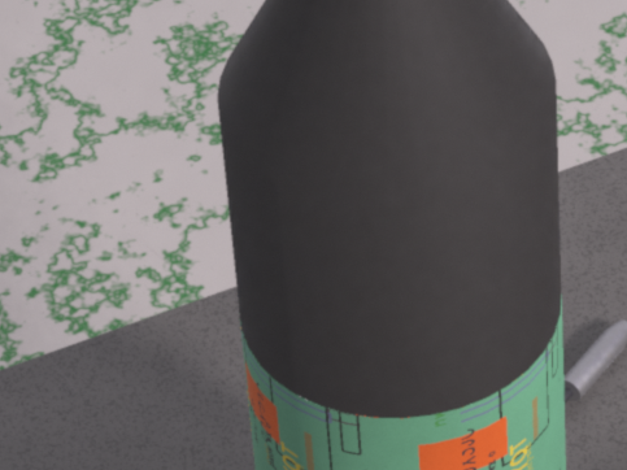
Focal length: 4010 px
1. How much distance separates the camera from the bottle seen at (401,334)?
104 centimetres
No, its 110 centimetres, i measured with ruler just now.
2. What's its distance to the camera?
110 centimetres
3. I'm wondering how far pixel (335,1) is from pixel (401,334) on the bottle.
10 centimetres
